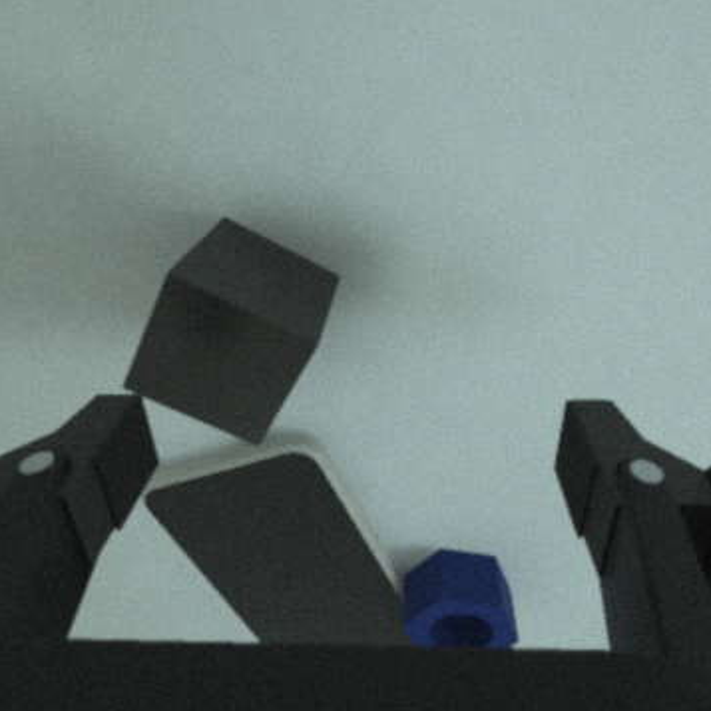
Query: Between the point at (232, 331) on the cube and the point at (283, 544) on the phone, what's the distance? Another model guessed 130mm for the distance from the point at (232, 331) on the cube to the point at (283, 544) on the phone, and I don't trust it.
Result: It comes to 116mm.
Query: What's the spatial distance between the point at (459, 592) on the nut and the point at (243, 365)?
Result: I get 129mm.
